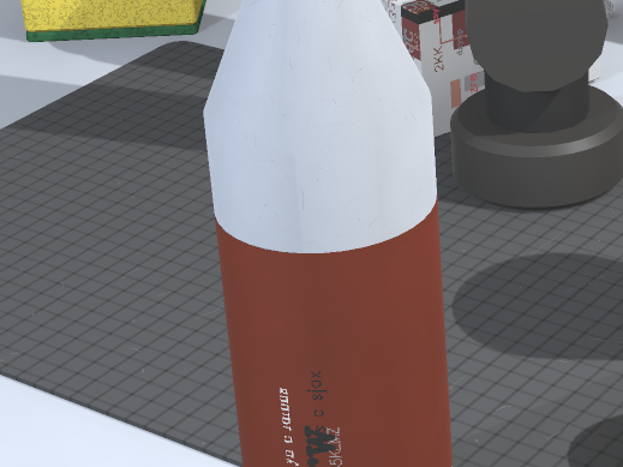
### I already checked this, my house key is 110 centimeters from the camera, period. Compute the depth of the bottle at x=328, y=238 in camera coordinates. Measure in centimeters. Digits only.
67.7

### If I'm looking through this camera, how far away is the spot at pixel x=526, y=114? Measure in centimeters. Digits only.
100.6

